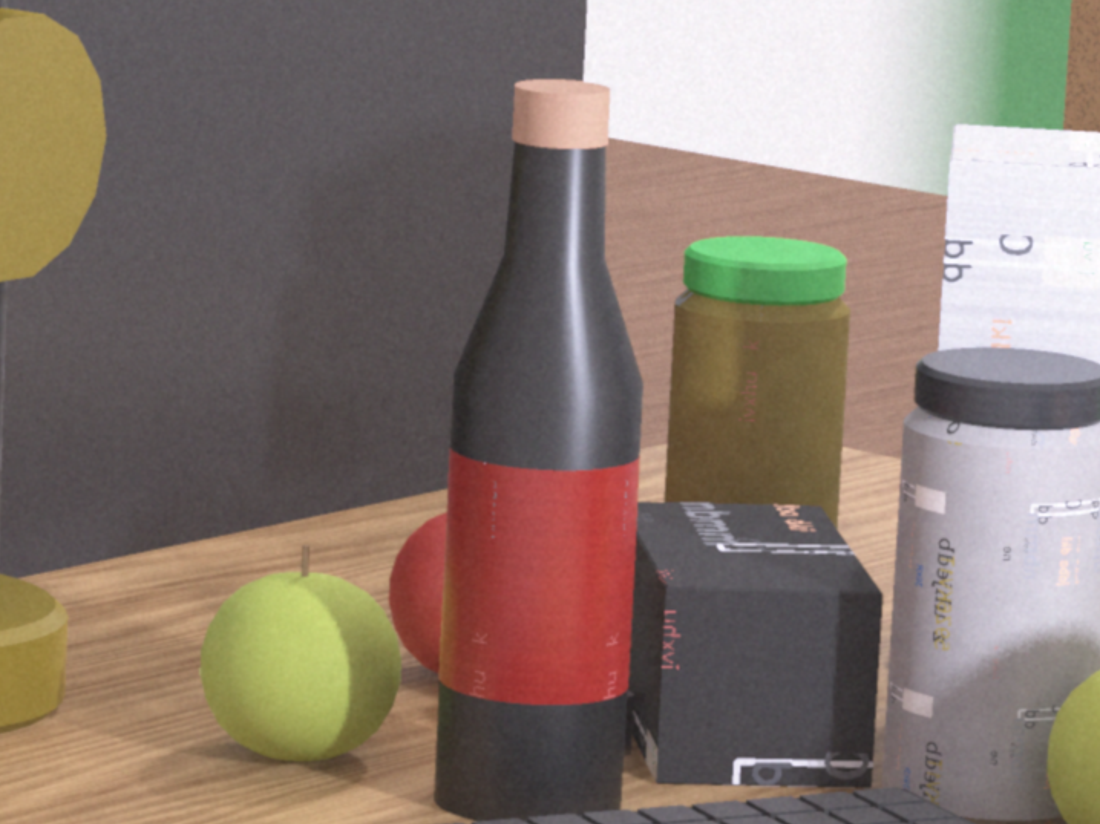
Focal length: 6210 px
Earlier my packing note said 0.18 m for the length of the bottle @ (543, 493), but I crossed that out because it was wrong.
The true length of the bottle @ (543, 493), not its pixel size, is 0.23 m.
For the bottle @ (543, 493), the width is 0.06 m.
